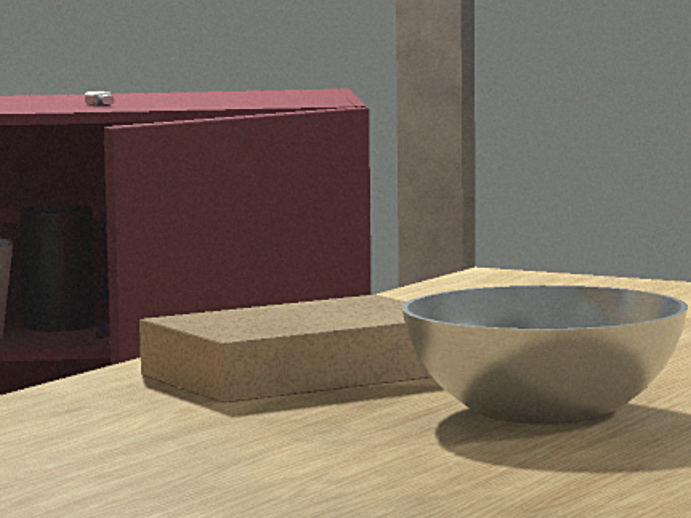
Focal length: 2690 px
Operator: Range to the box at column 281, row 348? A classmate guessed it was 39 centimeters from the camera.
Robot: 147 centimeters
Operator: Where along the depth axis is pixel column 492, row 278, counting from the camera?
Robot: 190 centimeters
